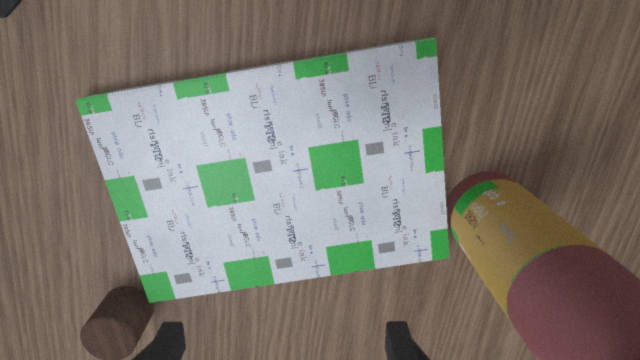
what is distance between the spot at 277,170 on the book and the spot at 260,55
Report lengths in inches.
They're about 2.7 in apart.
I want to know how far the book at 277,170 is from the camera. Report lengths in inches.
Around 10.1 in.
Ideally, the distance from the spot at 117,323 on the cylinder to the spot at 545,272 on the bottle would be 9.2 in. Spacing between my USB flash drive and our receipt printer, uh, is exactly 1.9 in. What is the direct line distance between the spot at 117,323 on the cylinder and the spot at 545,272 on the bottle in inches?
roughly 9.6 in
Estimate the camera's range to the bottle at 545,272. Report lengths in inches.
The camera is 7 in from the bottle at 545,272.
